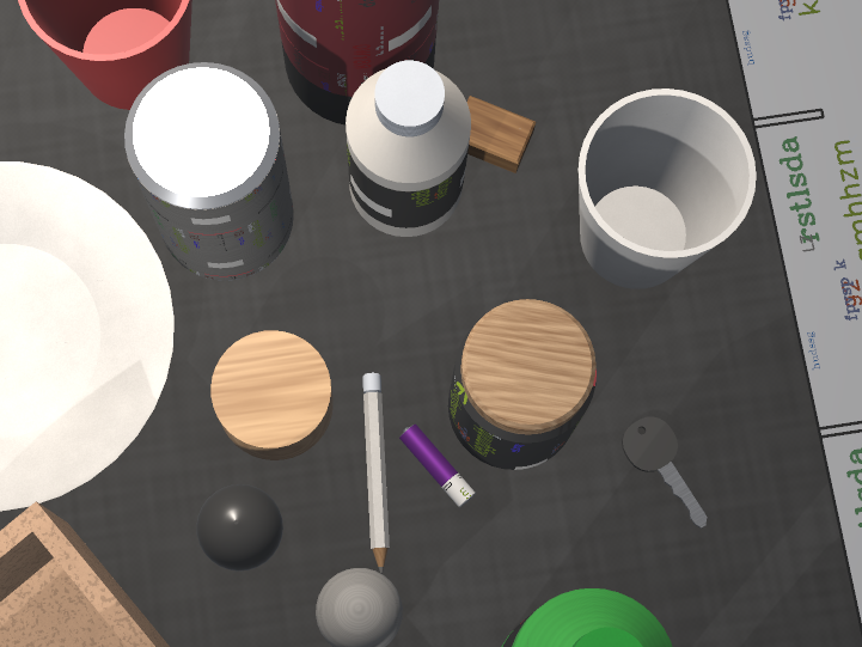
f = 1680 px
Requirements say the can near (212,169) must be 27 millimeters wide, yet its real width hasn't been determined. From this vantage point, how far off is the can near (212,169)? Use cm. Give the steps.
Physical size ≈ 6.4 cm
Opposite edges: (145, 200), (281, 141)
Size in the image = √((281 − 145)² + (200 − 141)²) = 148 px
Distance from the camera = focal length × physical size ÷ size in the image = 1680 × 6.4 ÷ 148 = 72.6 cm
